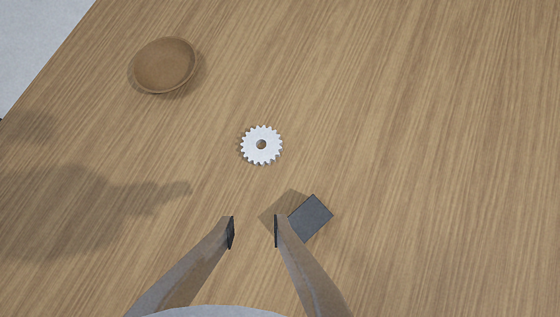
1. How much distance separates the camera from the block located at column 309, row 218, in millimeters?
238 millimetres
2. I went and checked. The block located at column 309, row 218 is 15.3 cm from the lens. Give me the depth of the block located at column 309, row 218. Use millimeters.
153 millimetres
